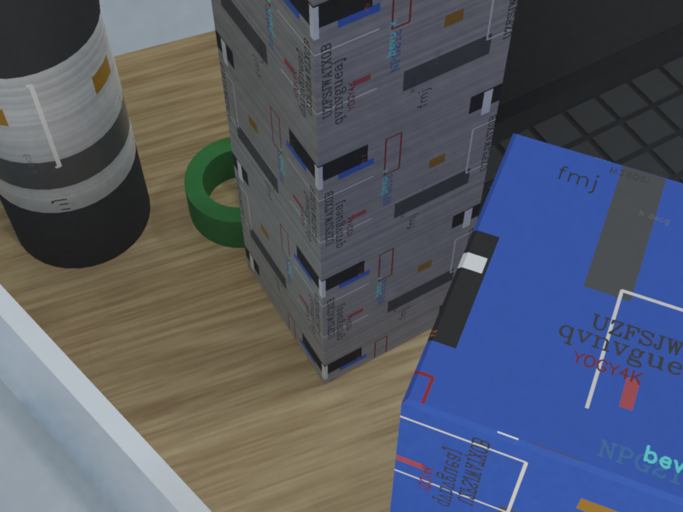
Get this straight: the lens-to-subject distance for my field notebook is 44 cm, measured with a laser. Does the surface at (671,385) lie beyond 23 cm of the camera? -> no
